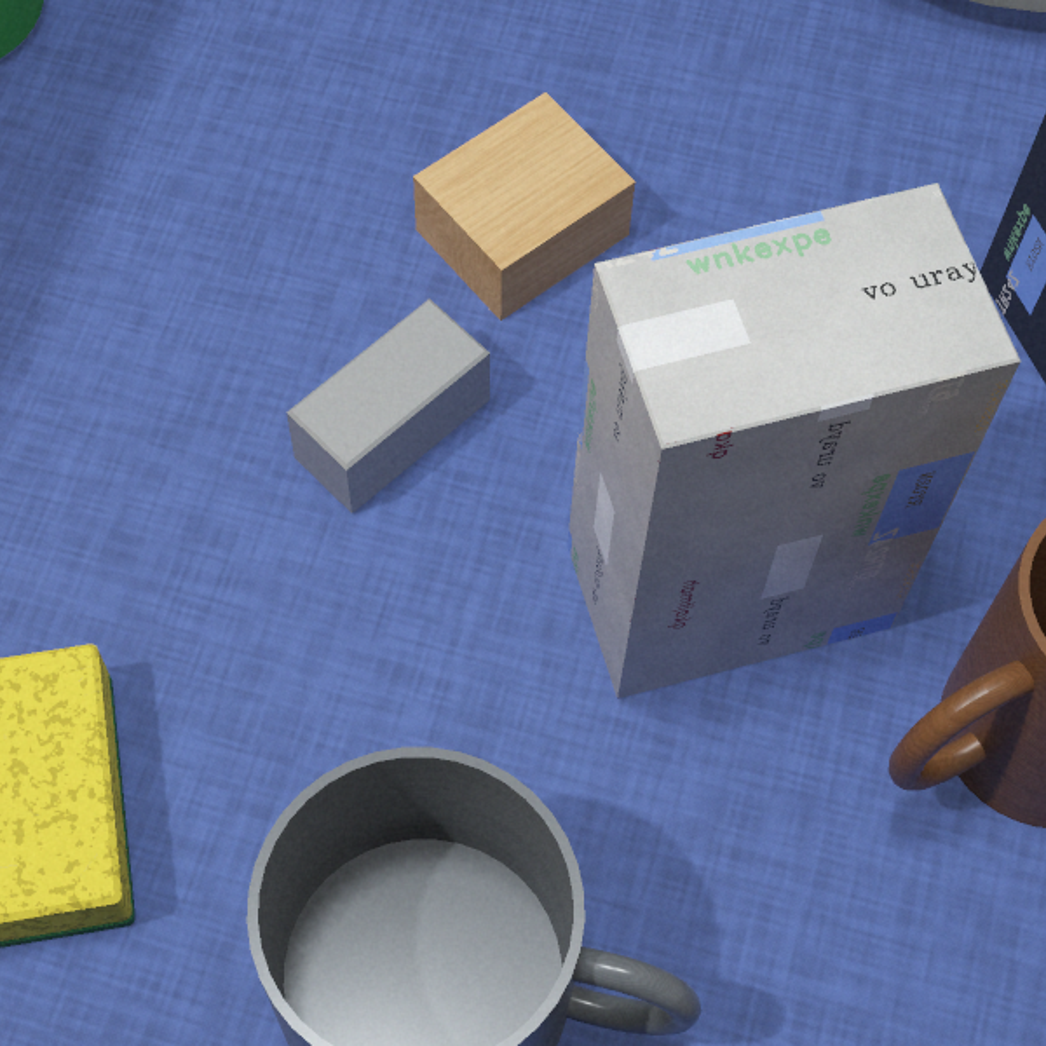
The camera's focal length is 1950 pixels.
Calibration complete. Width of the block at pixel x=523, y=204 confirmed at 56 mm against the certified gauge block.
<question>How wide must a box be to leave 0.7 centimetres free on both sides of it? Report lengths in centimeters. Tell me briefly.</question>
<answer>That would be 7 centimetres.</answer>
